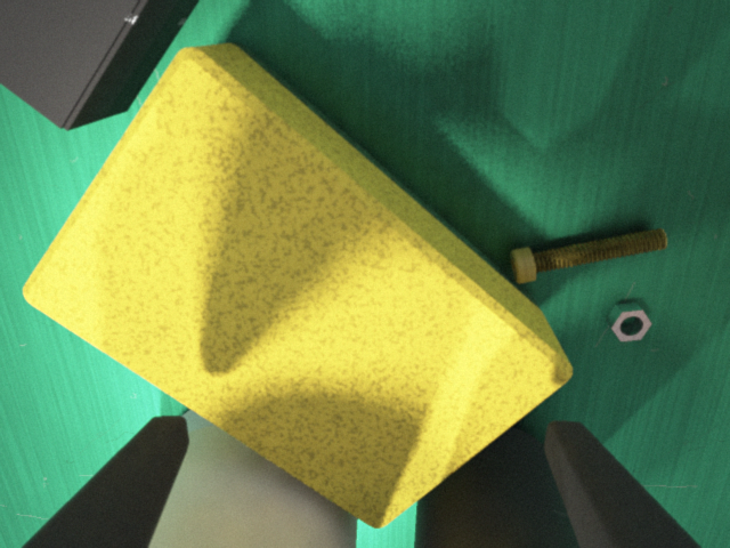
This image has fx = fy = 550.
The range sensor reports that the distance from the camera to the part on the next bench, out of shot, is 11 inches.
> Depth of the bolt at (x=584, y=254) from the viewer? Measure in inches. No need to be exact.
6 inches, roughly.
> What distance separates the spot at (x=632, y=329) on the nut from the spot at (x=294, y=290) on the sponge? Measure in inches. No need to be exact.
About 4 inches apart.
